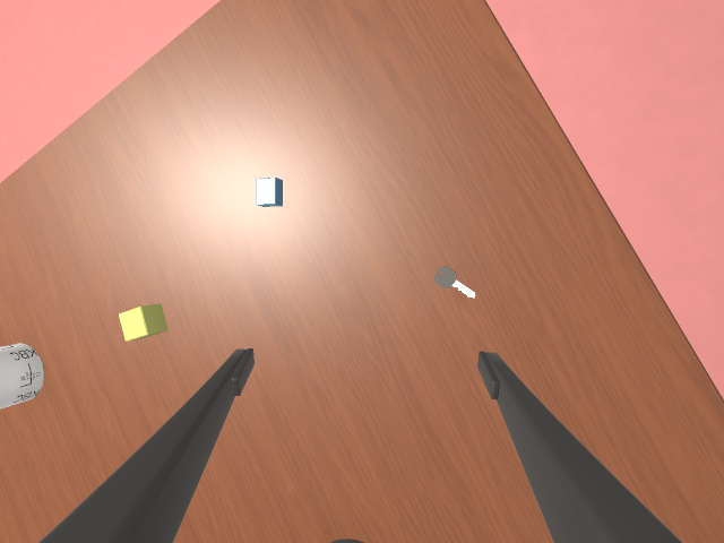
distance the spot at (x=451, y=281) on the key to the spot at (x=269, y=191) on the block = 20 cm.
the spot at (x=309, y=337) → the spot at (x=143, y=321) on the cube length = 18.2 cm.
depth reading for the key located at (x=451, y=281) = 39.3 cm.
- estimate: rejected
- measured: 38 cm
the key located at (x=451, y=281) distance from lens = 38 cm.
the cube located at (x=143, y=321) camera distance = 44.1 cm.
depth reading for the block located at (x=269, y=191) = 41.3 cm.
